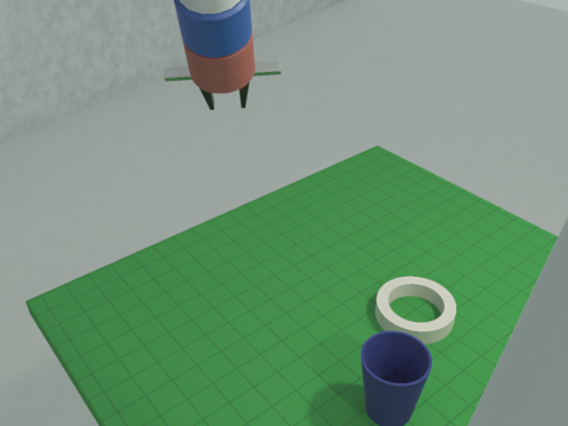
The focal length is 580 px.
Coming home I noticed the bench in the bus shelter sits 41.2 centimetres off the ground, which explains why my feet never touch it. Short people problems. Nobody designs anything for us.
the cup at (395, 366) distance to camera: 68.2 centimetres
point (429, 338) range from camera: 75.7 centimetres
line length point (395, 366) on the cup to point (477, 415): 45.1 centimetres
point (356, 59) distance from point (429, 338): 352.2 centimetres
